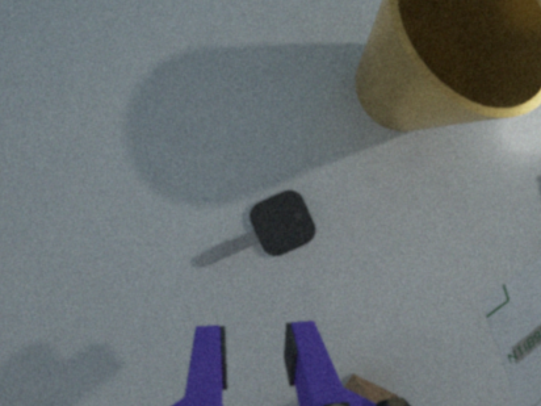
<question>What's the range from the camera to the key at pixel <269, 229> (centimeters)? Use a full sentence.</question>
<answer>The key at pixel <269, 229> sits 19.9 centimetres from the camera.</answer>
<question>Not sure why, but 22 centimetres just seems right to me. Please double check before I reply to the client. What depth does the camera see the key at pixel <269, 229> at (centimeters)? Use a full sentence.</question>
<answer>The range from the camera to the key at pixel <269, 229> is 19.9 centimetres.</answer>
